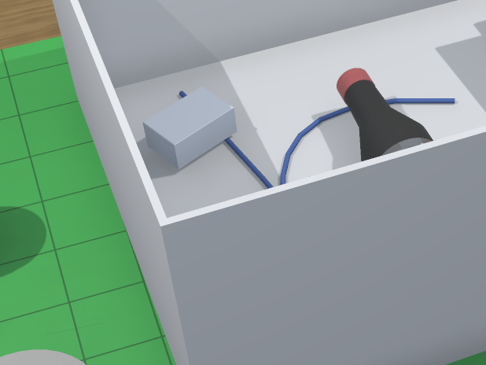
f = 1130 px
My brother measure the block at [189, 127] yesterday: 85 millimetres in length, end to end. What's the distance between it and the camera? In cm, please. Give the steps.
Real size = 8.5 cm (given)
Opposite edges: (153, 150), (227, 103)
Size in pixels = √((227 − 153)² + (150 − 103)²) = 88 px
Distance from the camera = focal length × real size / size in pixels = 1130 × 8.5 / 88 = 109.1 cm
